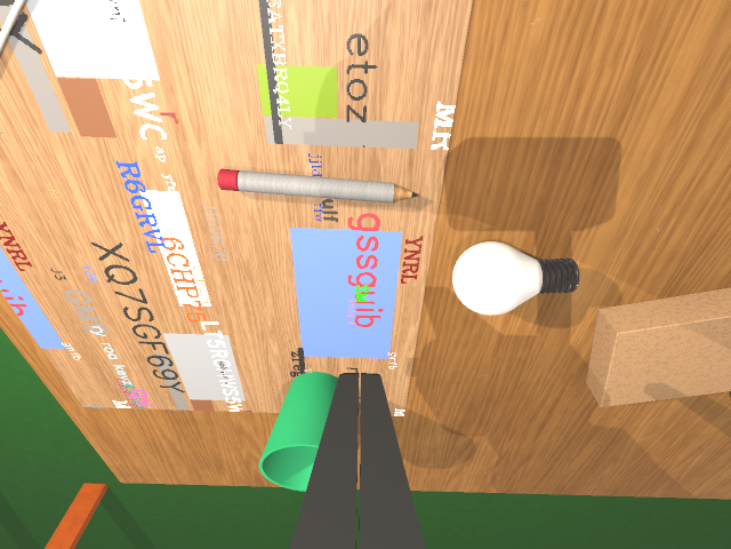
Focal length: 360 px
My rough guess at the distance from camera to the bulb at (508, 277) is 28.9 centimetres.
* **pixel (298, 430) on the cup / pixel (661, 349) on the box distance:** 31.4 centimetres
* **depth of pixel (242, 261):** 29.2 centimetres
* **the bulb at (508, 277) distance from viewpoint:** 24 centimetres
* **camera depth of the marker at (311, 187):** 24.1 centimetres
